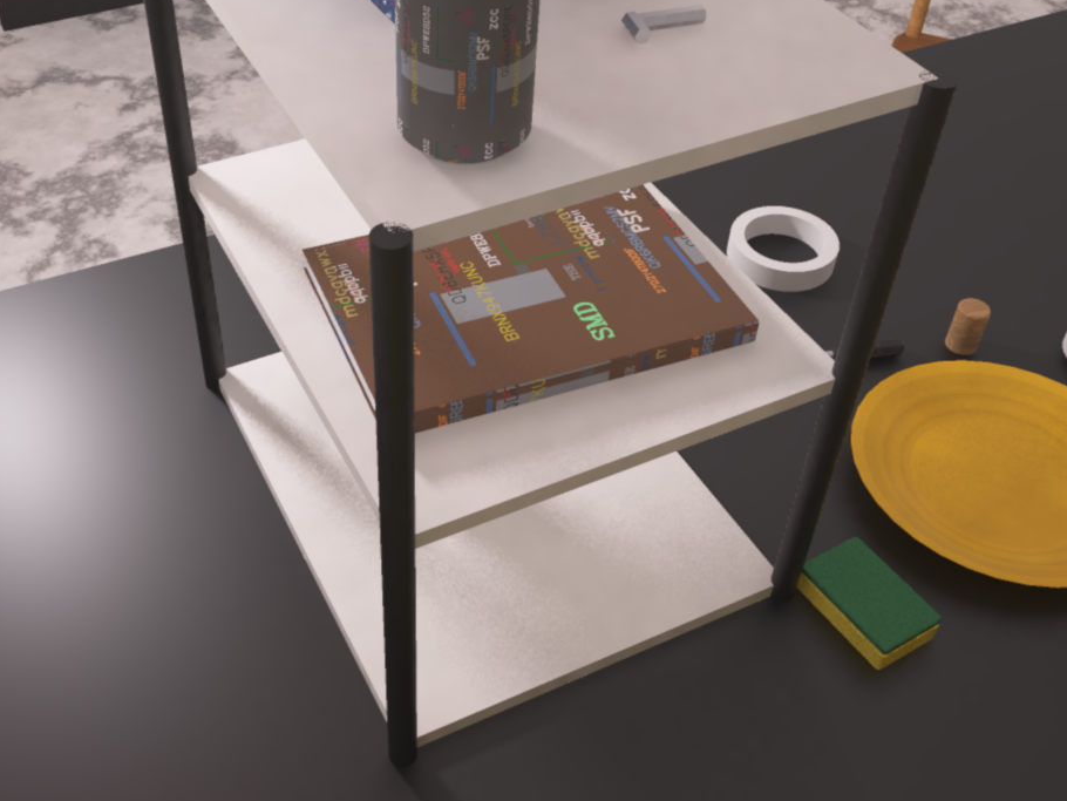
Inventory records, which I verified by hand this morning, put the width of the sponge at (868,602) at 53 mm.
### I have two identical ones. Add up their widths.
106 mm.

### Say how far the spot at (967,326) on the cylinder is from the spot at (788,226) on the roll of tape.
Roughly 181 mm.

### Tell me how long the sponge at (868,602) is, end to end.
Roughly 77 mm.

